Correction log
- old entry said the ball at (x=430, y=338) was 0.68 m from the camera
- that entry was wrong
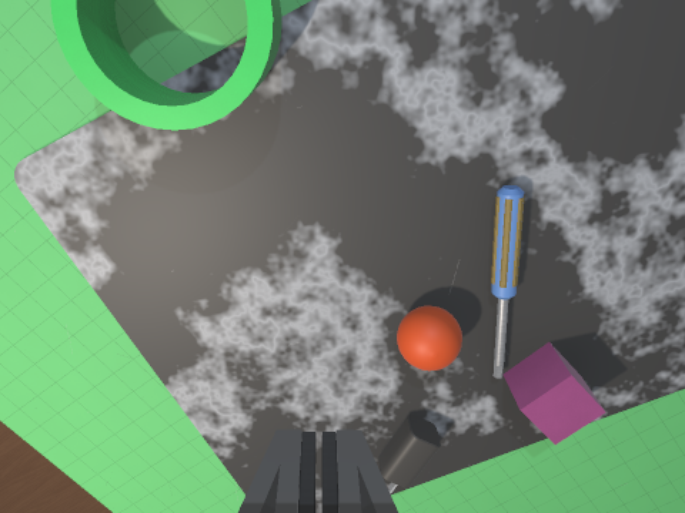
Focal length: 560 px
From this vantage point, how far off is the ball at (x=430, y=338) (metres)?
Around 0.329 m
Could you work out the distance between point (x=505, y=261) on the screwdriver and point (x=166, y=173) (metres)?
Around 0.206 m
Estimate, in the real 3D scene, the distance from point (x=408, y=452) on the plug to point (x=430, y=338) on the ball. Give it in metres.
Around 0.097 m
